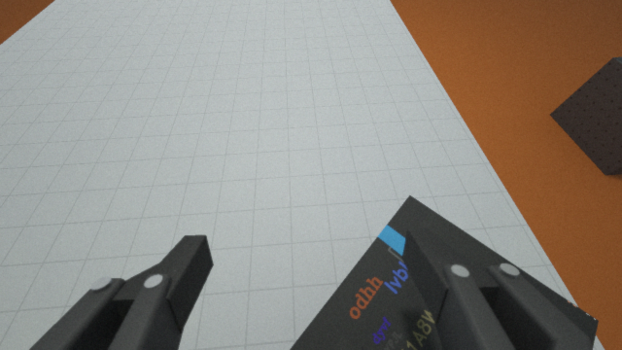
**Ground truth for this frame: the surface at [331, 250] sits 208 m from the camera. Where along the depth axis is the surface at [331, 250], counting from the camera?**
I think there's been a mix-up: it looks like 208 millimeters, not 208 m.

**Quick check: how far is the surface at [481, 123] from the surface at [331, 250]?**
About 1812 millimeters.

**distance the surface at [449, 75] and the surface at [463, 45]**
About 525 millimeters.

